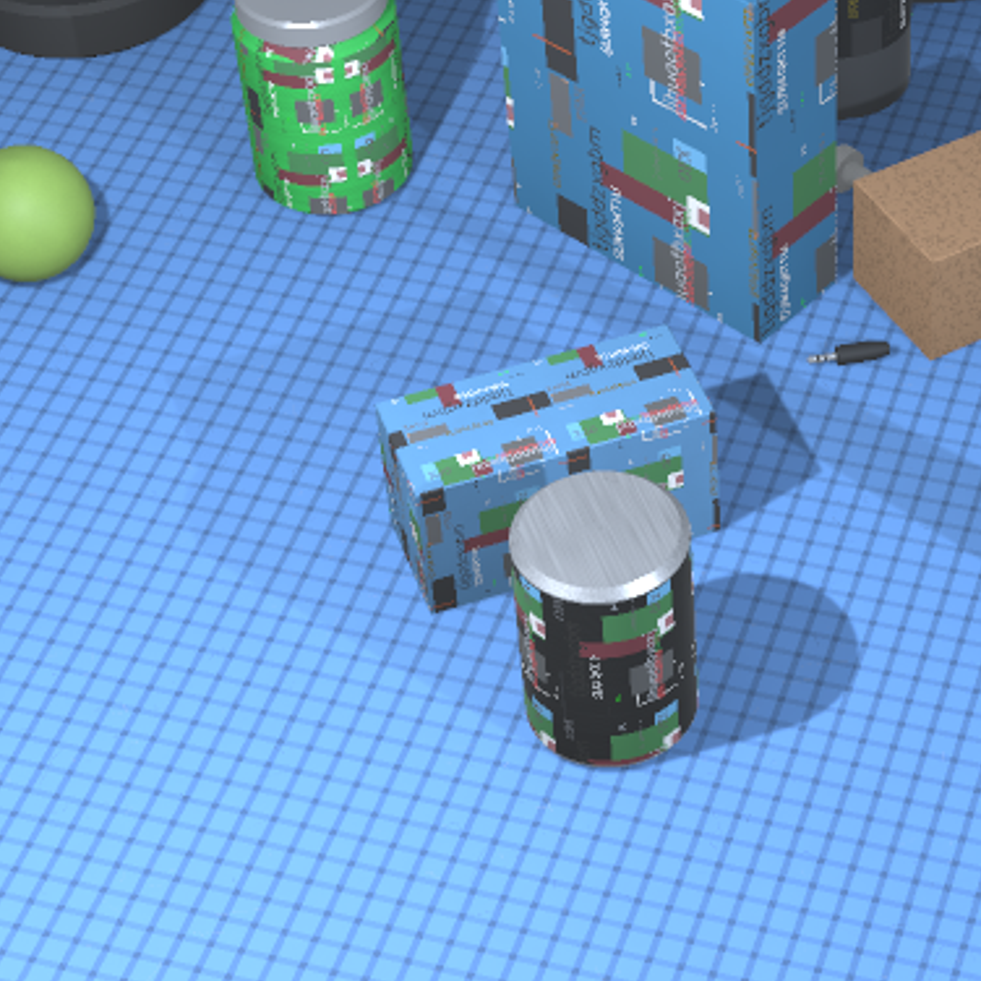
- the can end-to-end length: 0.4 feet
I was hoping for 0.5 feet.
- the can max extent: 0.4 feet
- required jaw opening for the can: 0.2 feet
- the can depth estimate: 4.3 feet
